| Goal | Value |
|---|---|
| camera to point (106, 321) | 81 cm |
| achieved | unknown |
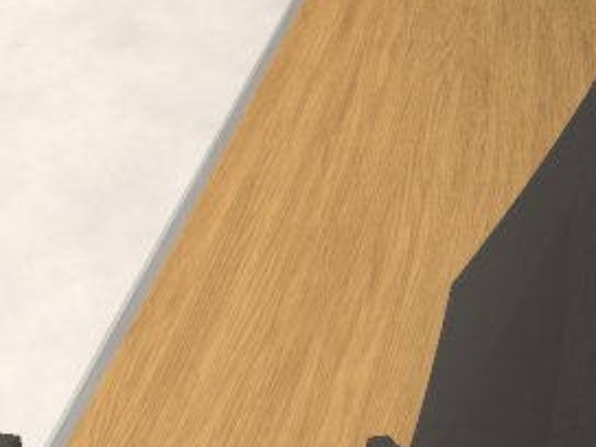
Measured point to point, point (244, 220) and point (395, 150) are 40 cm apart.
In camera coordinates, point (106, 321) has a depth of 29 cm.
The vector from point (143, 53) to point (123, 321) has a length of 20 cm.
